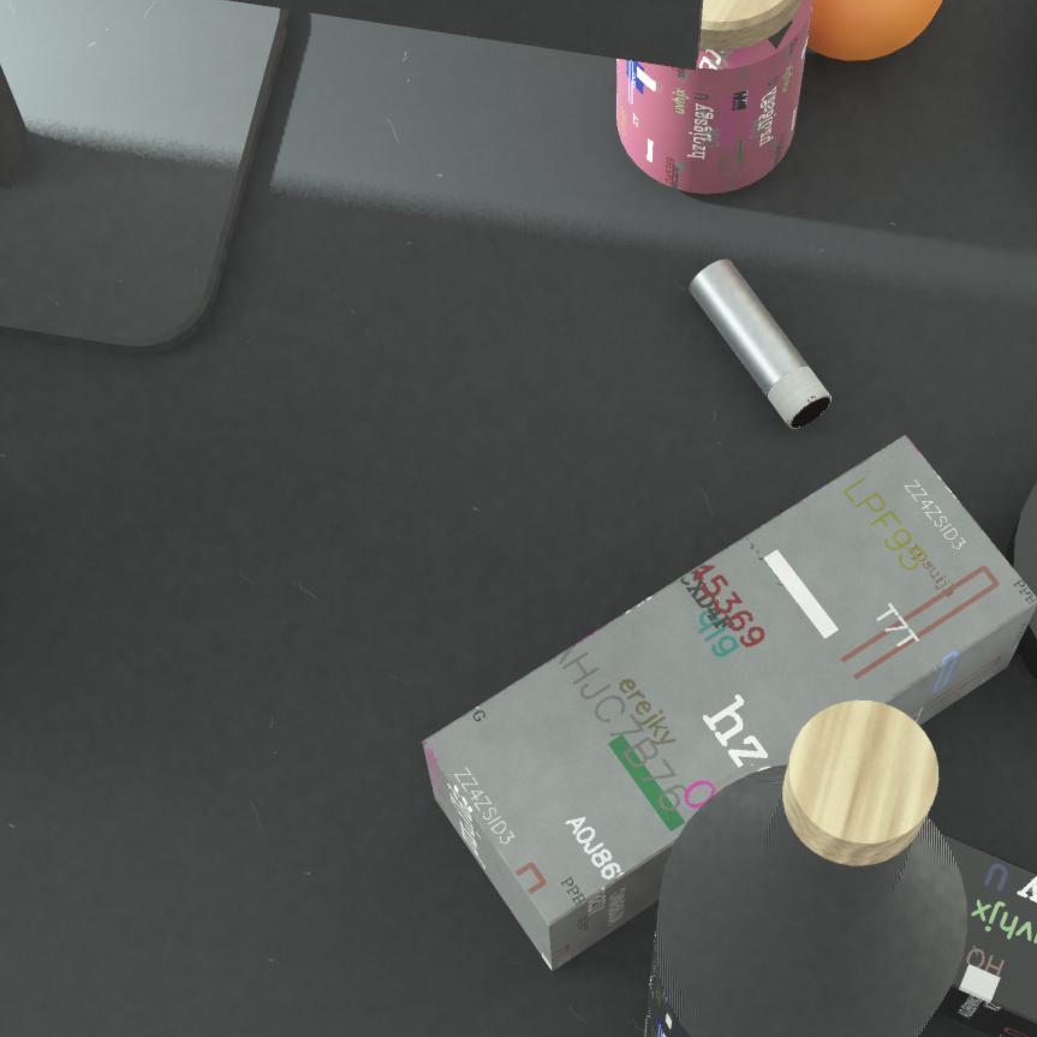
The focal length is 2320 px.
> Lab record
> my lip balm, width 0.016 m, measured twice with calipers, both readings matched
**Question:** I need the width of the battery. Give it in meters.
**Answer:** My estimate is 0.02 m.

